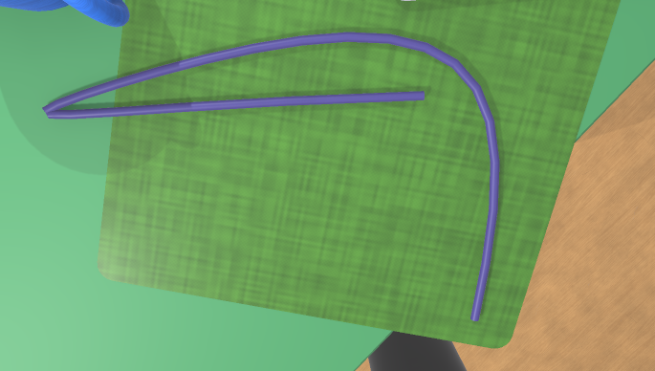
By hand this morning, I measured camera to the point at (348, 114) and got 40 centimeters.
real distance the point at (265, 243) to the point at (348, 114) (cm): 11.6
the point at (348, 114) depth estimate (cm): 40
